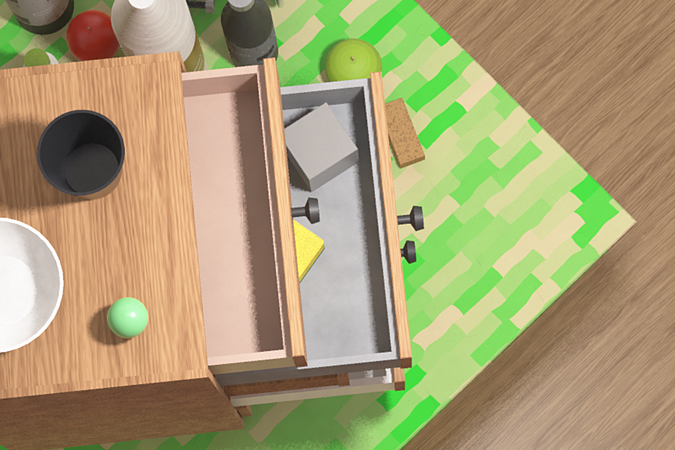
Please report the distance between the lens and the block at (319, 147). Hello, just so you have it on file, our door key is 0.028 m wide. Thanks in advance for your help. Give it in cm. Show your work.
True size ≈ 6.6 cm
Endpoints: (292, 164), (344, 130)
Apparent size = √((344 - 292)² + (164 - 130)²) = 62 px
Focal length ≈ 2180 px
Distance = focal length × true size / apparent size = 2180 × 6.6 / 62 = 232.1 cm
